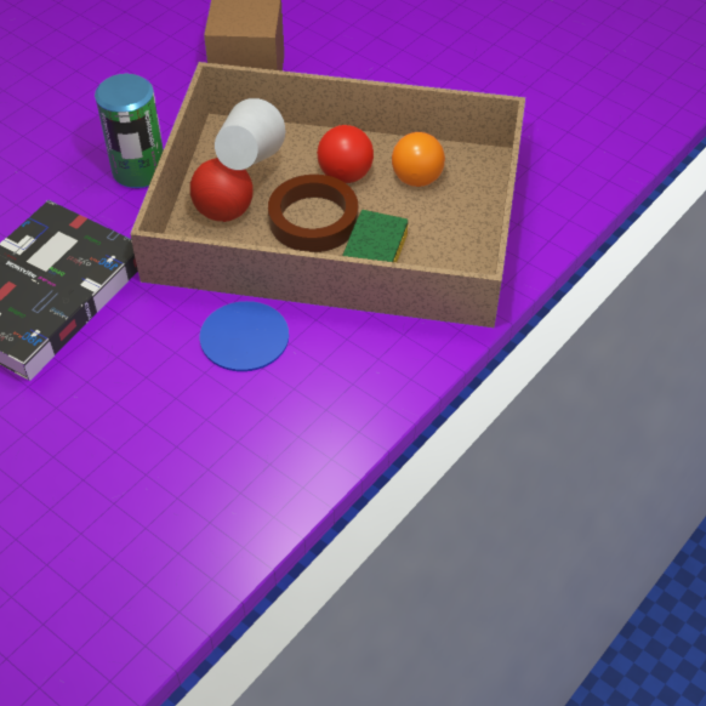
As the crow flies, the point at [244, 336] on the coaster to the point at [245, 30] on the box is 42.7 cm.
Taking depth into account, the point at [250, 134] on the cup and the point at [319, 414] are 32.5 cm apart.
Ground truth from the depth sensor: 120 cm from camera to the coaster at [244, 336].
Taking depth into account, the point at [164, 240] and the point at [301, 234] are 15.5 cm apart.
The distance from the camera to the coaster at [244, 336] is 120 cm.
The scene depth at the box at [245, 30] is 139 cm.
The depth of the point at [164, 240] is 119.7 cm.
